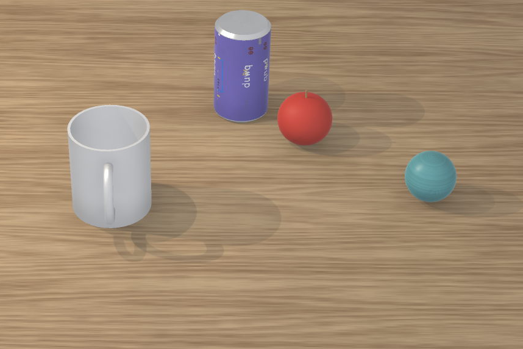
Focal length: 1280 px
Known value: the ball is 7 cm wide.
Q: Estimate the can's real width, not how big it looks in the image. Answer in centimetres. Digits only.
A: 8
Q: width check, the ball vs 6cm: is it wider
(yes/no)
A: Yes.
